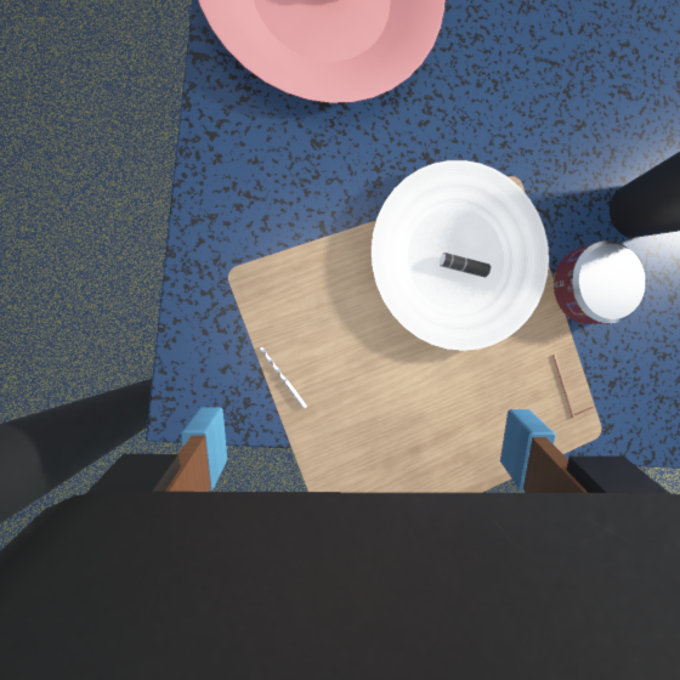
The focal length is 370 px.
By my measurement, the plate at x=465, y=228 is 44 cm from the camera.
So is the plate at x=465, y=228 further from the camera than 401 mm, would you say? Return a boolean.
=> True
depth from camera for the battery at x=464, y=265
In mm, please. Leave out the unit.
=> 423
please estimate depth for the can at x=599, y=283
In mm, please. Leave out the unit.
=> 428
